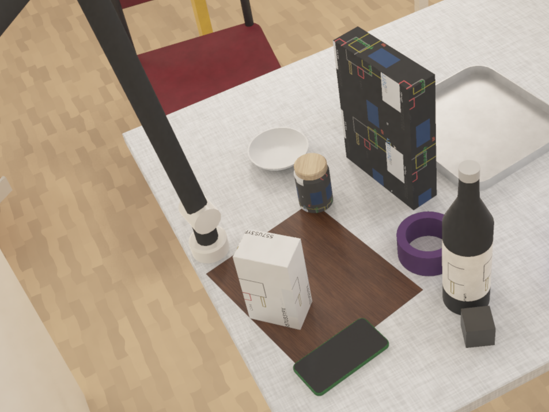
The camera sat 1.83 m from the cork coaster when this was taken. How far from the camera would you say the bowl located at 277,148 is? 1.73 m.
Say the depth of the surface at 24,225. 2.86 m.
